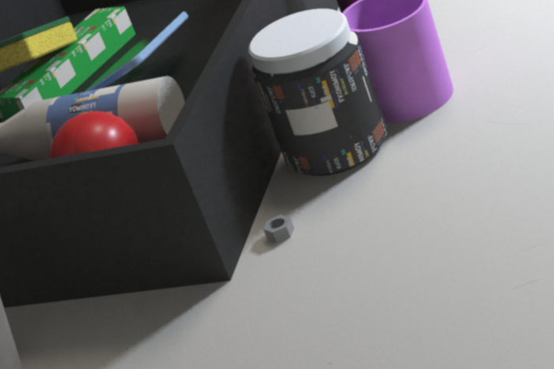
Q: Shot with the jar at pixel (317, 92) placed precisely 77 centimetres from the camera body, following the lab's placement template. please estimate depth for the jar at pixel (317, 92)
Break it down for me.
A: Depth ≈ 77.0 cm (from the question)
There's nothing to calculate: the depth is 77.0 cm.
